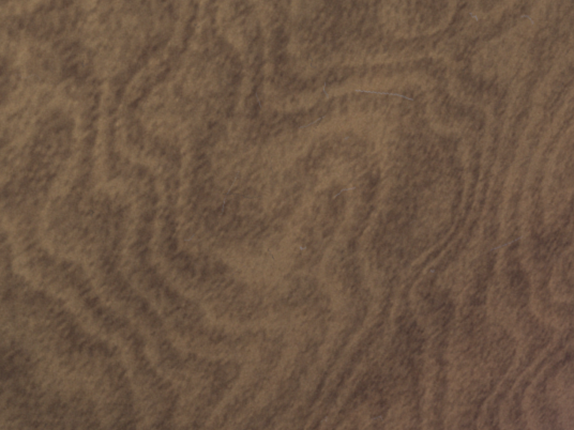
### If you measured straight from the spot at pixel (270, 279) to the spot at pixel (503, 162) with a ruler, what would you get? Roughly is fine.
About 7 cm

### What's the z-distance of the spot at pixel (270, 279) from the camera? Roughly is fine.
About 46 cm

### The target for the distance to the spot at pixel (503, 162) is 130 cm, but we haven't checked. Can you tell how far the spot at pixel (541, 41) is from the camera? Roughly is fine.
About 49 cm

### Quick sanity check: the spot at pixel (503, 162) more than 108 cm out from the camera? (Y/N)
N

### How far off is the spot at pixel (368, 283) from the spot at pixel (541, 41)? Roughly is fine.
About 6 cm

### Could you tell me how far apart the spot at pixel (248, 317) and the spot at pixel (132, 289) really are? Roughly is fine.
About 4 cm

